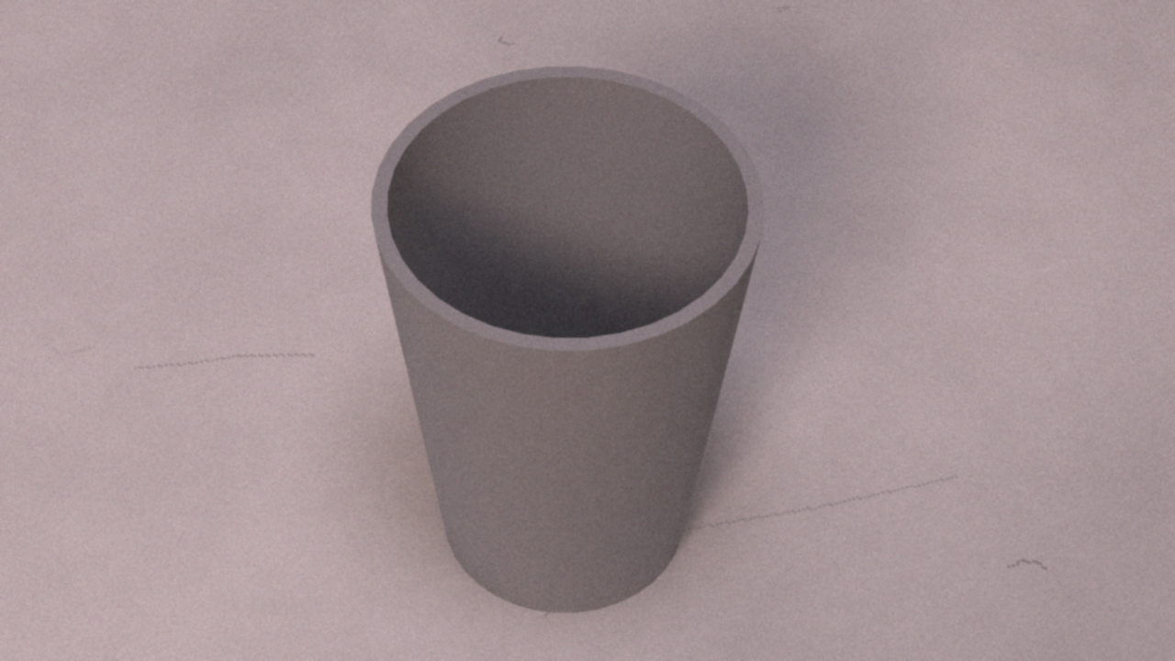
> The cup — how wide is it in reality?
6.7 centimeters
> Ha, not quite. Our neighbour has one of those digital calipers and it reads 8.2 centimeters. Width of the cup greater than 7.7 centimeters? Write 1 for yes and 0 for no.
1
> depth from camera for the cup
67.4 centimeters
